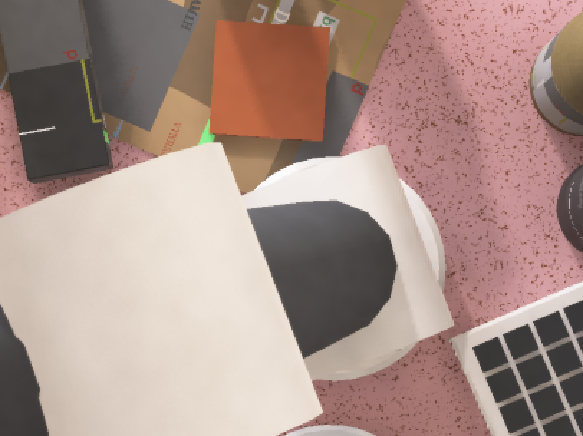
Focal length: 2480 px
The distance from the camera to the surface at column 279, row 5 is 1446 mm.
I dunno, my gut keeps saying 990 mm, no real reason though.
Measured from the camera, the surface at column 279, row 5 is 1446 mm away.
